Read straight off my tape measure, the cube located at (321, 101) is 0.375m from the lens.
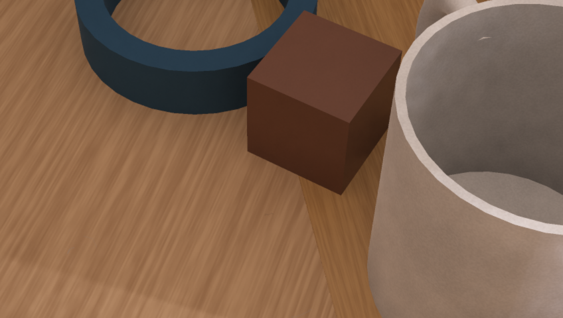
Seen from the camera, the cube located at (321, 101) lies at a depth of 0.375m.
